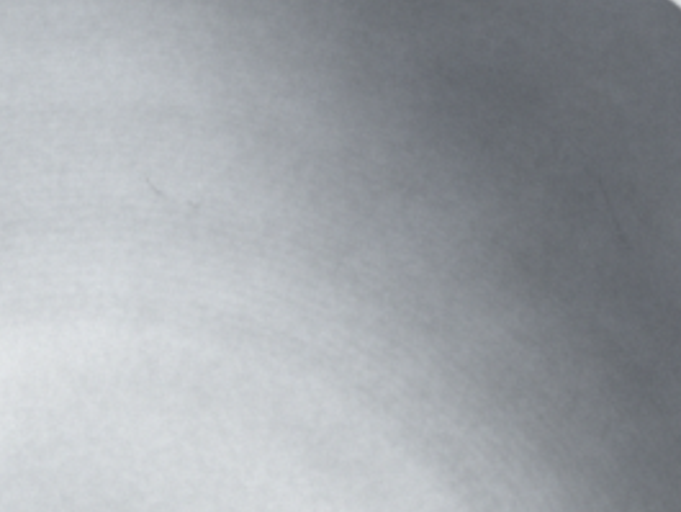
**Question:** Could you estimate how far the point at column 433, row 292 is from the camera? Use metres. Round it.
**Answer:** 0.35

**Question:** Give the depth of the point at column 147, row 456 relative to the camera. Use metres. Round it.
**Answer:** 0.35

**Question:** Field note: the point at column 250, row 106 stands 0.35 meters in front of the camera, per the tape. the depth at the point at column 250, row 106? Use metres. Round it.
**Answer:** 0.35

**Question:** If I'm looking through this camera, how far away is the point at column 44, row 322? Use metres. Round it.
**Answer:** 0.35

